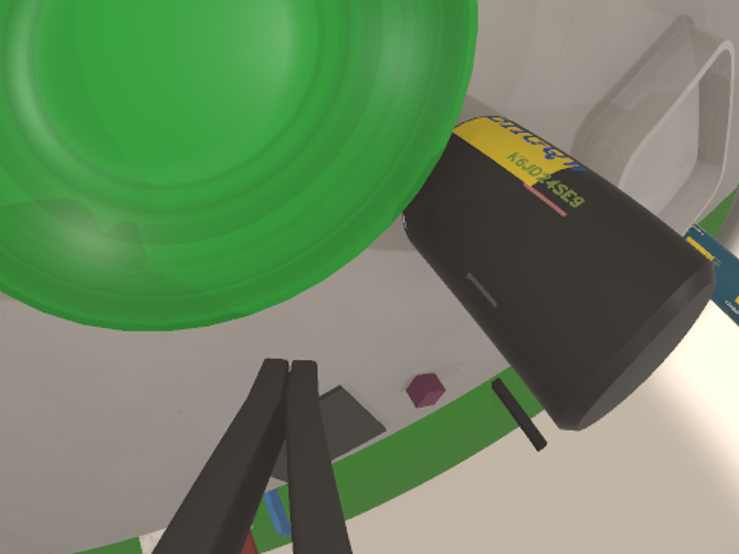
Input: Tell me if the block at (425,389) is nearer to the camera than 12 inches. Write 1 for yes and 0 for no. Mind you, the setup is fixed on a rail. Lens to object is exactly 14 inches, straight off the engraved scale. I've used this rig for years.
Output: 0
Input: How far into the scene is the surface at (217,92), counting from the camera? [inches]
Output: about 5.5 inches
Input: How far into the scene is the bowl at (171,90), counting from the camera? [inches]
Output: about 5.2 inches
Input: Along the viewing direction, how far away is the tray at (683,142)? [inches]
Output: about 12.8 inches
